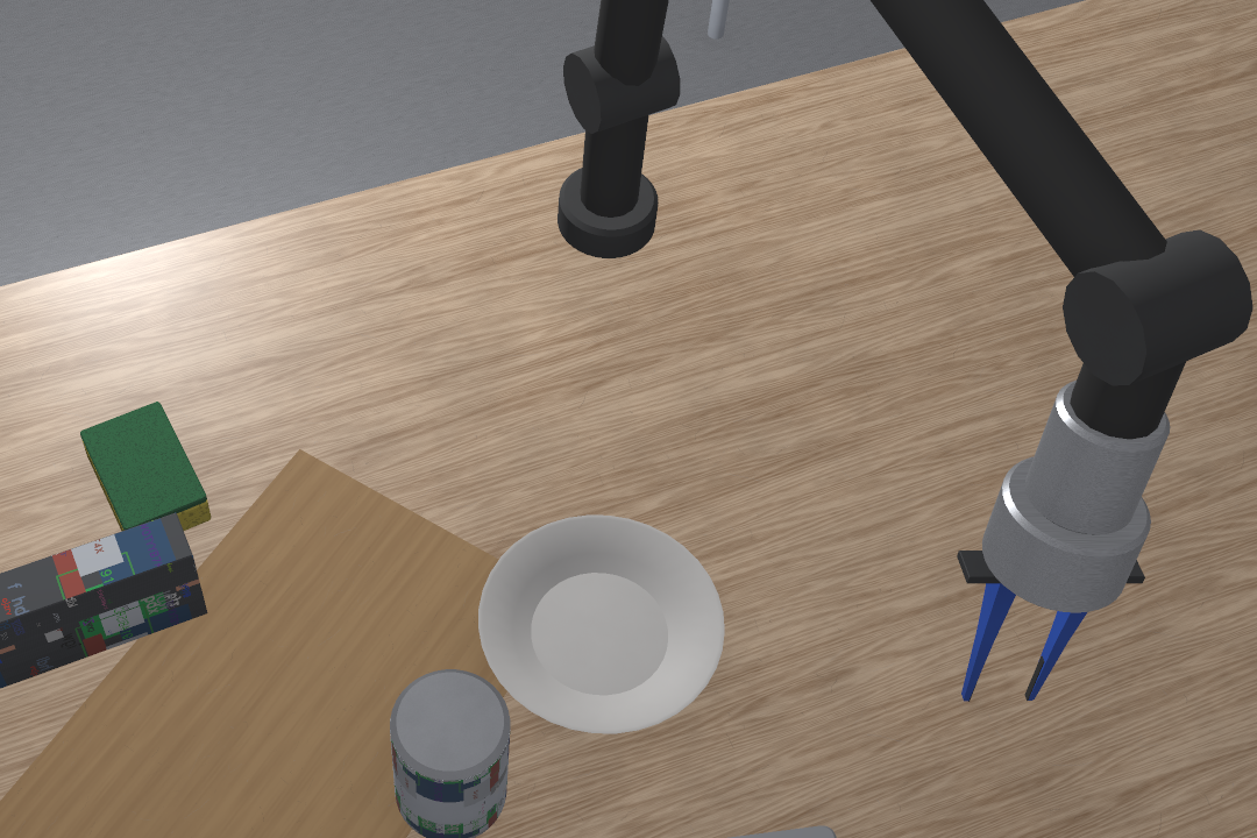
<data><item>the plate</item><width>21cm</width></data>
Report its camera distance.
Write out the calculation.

Physical span = 21.0 cm (your figure)
Endpoints: (478, 624), (723, 624)
Apparent span = 723 - 478 = 245 px
Focal length: about 1690 px
Depth = focal length * physical span / apparent span = 1690 * 21.0 / 245 = 144.9 cm
